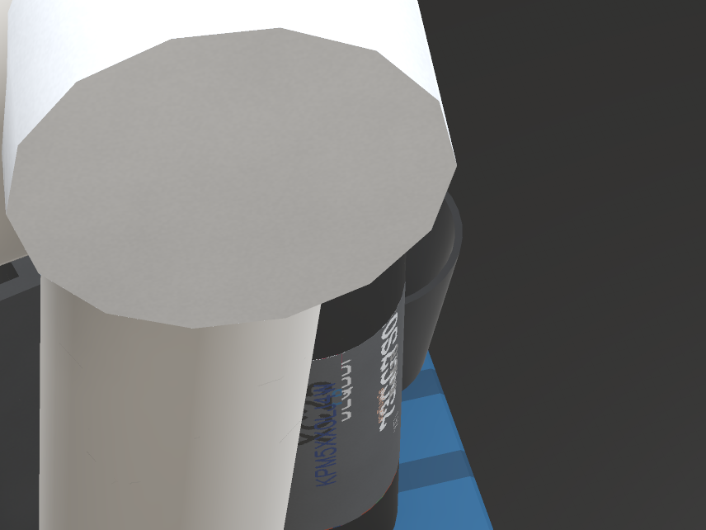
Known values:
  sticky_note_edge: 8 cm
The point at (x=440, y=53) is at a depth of 235.1 cm.
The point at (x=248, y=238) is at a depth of 34 cm.
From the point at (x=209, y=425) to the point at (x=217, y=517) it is 3.2 cm.
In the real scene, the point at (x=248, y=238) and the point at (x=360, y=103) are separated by 3.3 cm, point to point.
